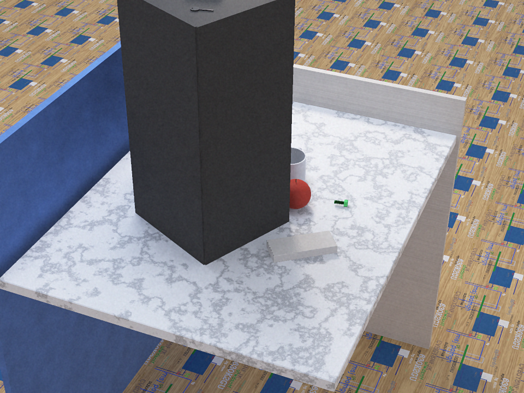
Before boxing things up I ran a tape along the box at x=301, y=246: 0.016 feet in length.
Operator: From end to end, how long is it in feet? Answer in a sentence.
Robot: I think there's been a mix-up: it looks like 0.5 feet, not 0.016 feet.
